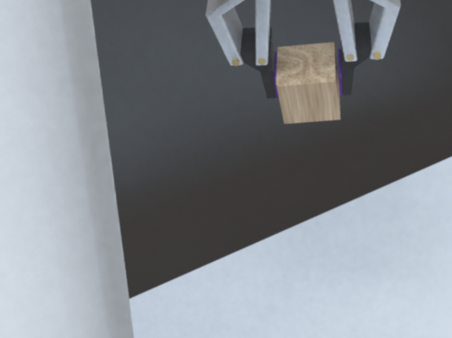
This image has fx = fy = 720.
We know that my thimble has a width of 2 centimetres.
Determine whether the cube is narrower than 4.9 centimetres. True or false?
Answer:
True
